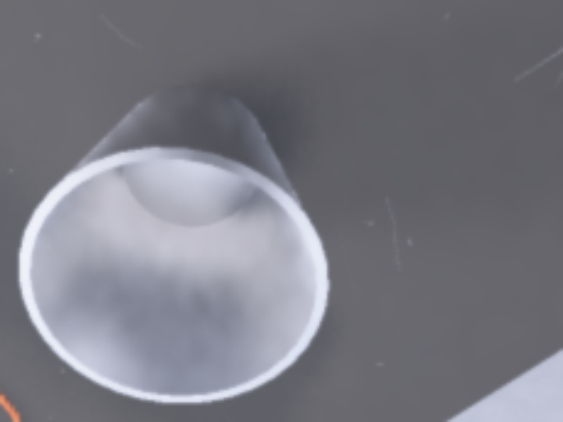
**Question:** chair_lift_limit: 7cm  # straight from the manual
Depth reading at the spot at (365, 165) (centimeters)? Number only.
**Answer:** 26.3

